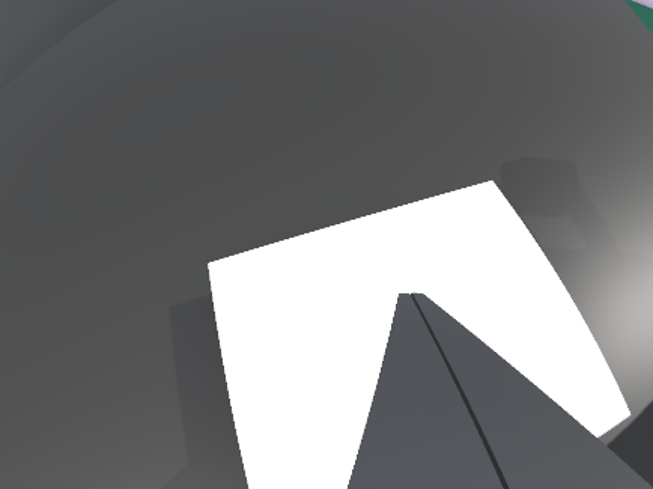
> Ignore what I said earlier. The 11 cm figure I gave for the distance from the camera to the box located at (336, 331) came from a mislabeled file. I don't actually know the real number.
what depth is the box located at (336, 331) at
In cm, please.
Roughly 14.5 cm from the viewpoint.
